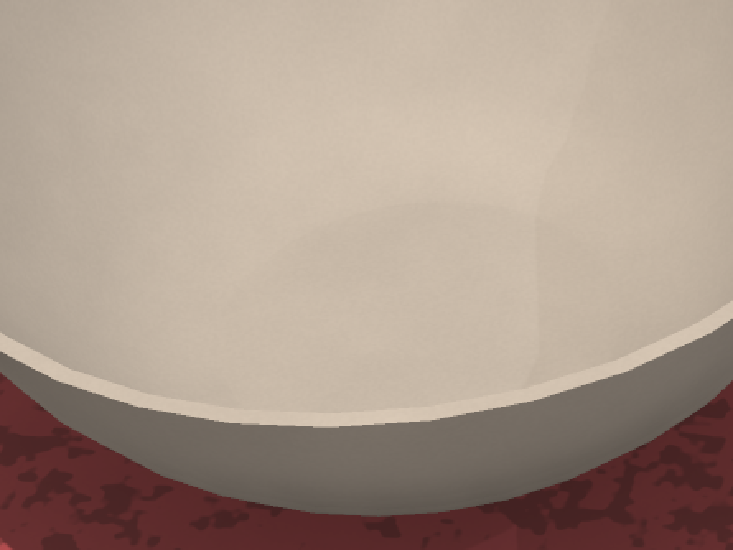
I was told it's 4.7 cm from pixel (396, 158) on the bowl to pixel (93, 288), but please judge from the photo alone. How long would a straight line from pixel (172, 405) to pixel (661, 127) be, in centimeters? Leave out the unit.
13.9
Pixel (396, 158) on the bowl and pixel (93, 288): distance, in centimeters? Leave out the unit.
6.5
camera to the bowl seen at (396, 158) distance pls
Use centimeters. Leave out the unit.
60.3
